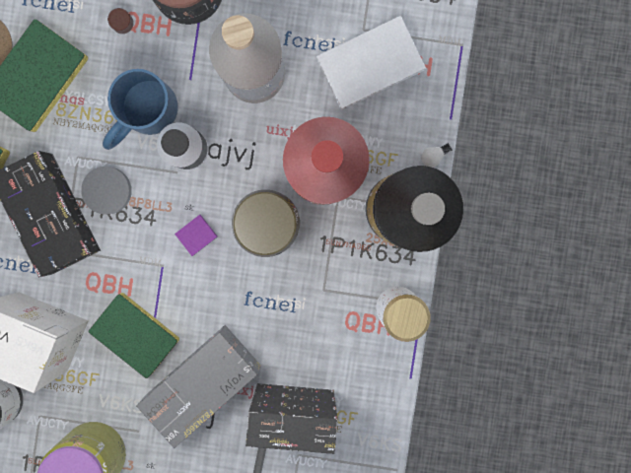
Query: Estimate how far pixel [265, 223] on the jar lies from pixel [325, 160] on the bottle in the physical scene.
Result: ~21.9 cm
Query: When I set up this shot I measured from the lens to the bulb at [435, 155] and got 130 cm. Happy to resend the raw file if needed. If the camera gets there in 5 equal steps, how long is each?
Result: 26 cm
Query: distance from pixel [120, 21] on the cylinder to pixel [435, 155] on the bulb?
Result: ~41.4 cm
